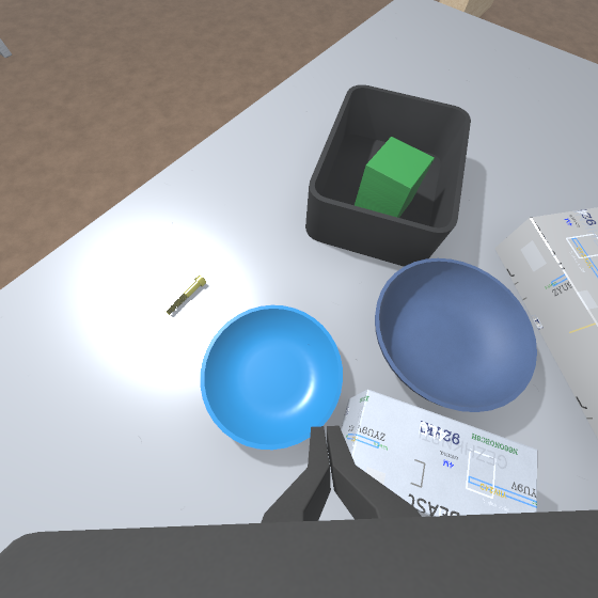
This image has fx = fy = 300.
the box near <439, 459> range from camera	158 millimetres
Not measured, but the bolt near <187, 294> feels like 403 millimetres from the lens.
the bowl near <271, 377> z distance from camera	229 millimetres
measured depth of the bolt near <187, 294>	252 millimetres
